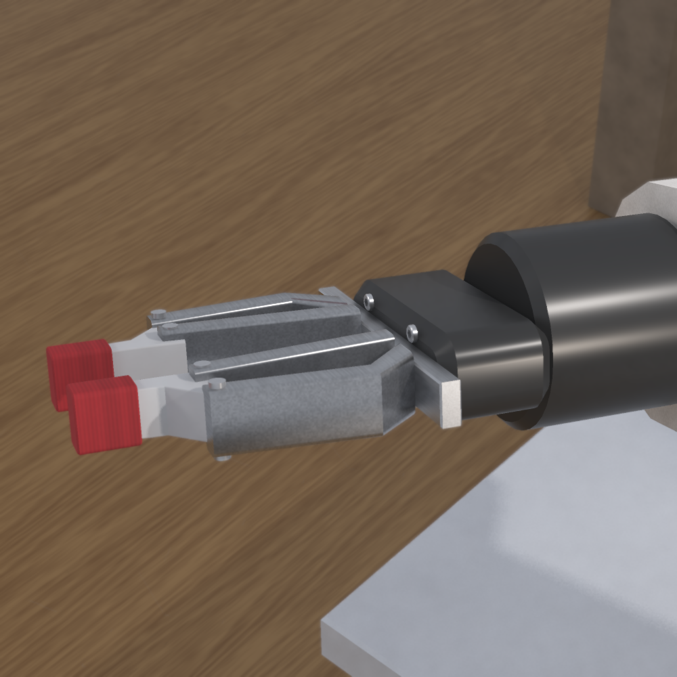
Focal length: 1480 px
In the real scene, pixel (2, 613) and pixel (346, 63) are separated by 121 cm, point to point.
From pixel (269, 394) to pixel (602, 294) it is 10 cm.
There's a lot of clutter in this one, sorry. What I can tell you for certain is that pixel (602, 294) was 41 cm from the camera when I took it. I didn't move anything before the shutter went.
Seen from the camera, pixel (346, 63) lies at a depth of 241 cm.
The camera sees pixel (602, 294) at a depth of 41 cm.
